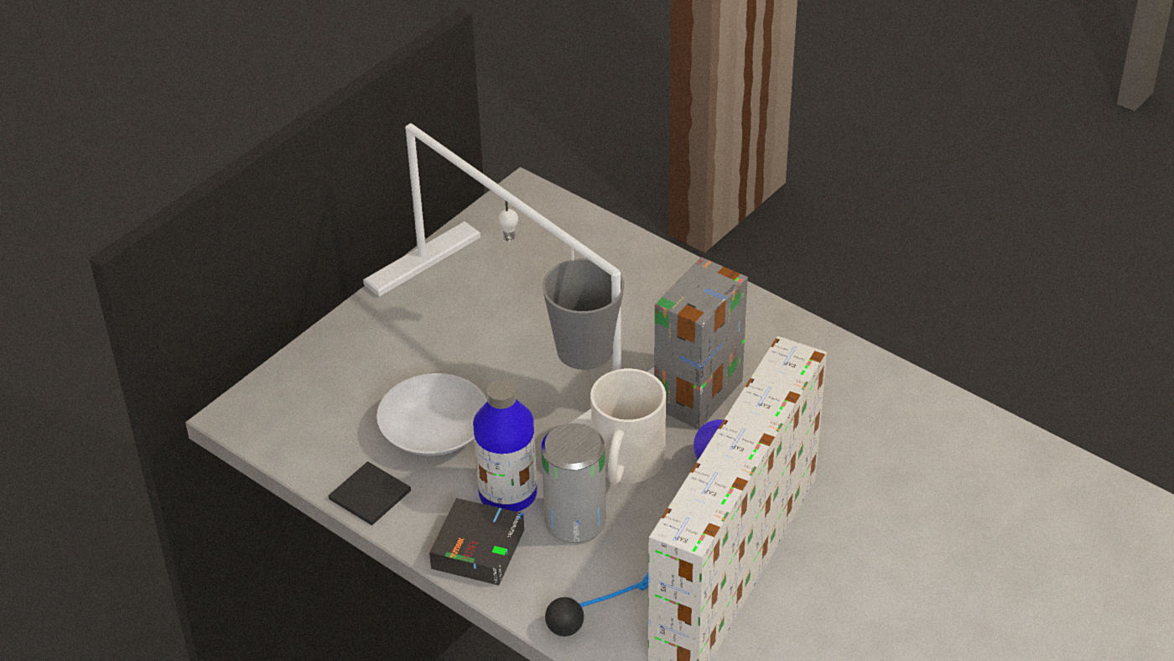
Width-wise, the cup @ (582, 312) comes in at 0.08 m.
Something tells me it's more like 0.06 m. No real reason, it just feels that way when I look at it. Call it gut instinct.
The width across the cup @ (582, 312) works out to 0.08 m.
